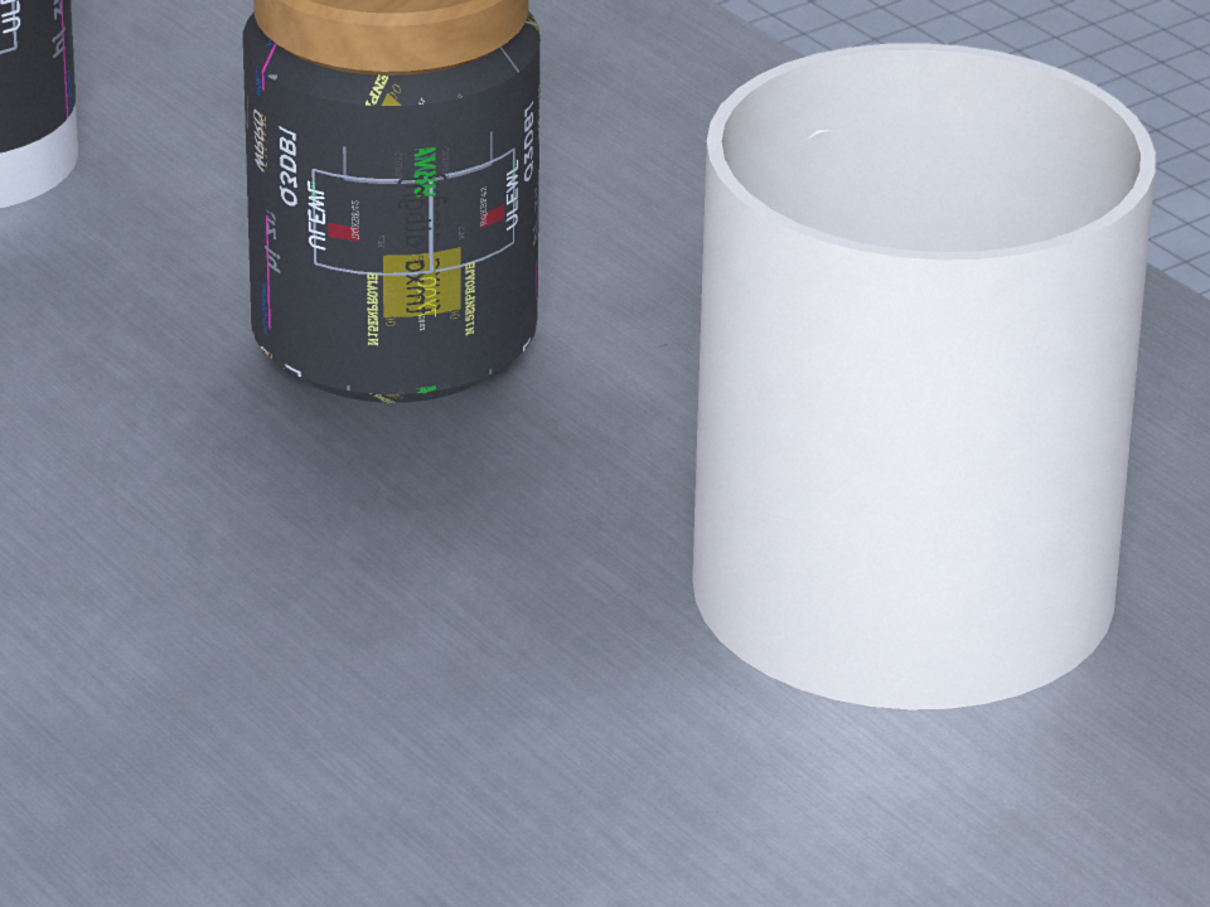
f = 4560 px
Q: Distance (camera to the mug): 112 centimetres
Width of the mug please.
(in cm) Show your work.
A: Distance from the camera = 112.0 cm (from the question)
Opposite edges: (700, 360), (1133, 391)
Size in pixels = √((1133 − 700)² + (391 − 360)²) = 434 px
Physical size = distance from the camera × size in pixels ÷ focal length = 112.0 × 434 ÷ 4560 = 10.7 cm
